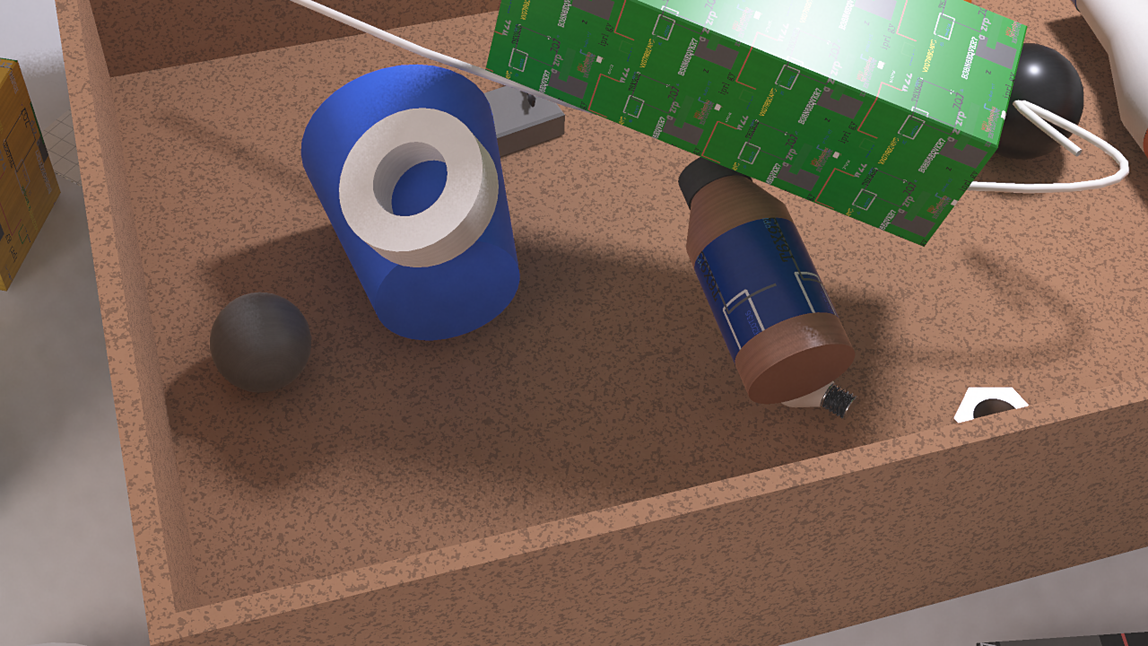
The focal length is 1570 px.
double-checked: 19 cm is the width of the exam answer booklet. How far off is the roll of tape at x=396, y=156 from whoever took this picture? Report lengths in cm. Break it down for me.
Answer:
Real size ≈ 6.5 cm
Opposite edges: (364, 133), (474, 242)
Apparent size = sqrt((474 - 364)^2 + (242 - 133)^2) = 155 px
Depth = focal length * real size / apparent size = 1570 * 6.5 / 155 = 65.8 cm
